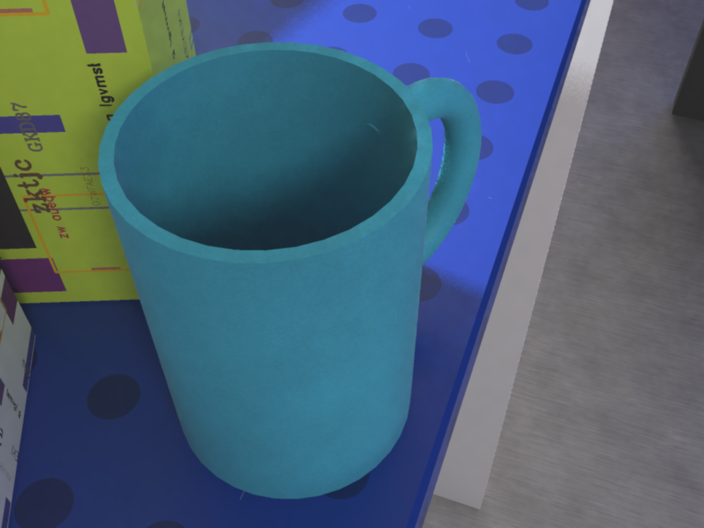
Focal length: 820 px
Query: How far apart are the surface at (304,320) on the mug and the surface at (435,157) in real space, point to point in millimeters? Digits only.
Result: 157
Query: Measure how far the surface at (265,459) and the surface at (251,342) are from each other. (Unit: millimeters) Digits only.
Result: 49
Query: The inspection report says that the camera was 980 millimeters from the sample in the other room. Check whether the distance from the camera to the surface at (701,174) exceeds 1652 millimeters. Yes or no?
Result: no
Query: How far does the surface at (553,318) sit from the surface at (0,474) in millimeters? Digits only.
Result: 1087
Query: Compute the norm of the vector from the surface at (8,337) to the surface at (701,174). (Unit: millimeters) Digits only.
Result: 1401
